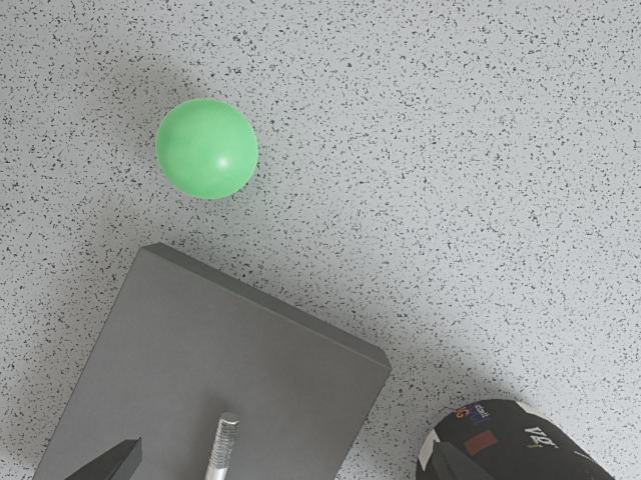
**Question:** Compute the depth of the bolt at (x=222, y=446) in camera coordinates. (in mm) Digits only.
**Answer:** 164

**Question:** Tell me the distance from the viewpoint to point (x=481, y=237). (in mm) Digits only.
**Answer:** 192

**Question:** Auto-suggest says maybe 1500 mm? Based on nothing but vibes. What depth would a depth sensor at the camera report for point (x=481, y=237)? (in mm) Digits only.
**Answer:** 192

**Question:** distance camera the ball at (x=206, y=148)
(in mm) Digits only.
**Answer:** 149

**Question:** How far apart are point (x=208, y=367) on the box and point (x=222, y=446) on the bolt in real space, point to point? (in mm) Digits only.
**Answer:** 31

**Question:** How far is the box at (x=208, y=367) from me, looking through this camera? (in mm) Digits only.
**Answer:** 171

